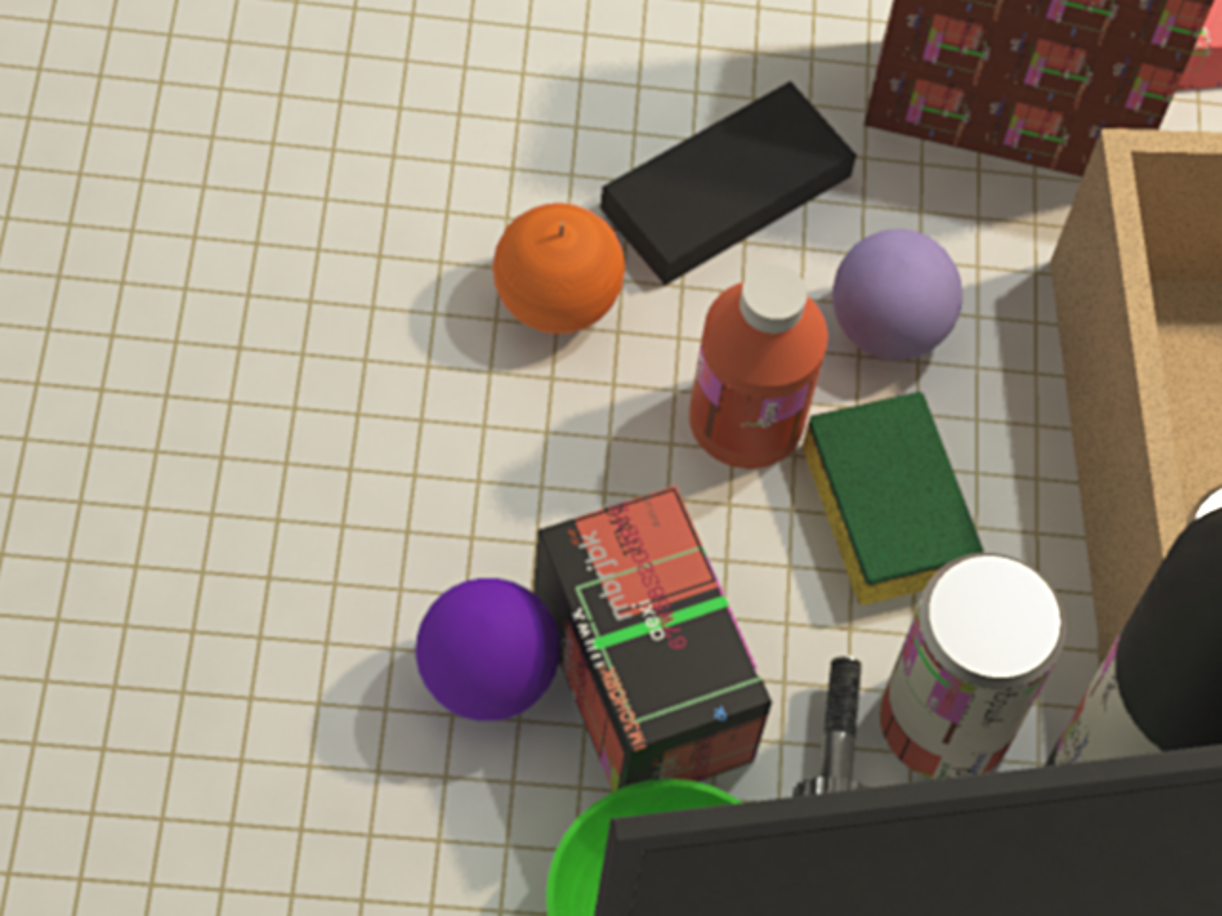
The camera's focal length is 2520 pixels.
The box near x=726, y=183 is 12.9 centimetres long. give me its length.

12.9 centimetres

